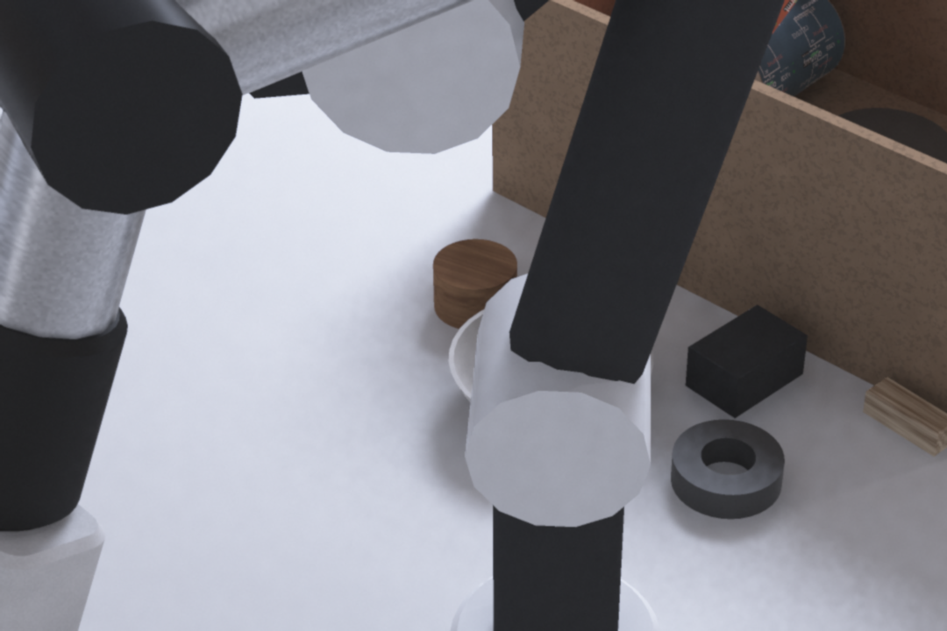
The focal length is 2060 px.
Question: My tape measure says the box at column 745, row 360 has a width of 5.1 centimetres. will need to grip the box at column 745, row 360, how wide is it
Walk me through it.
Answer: True size = 5.1 cm (from the question)
So the width is 5.1 cm.
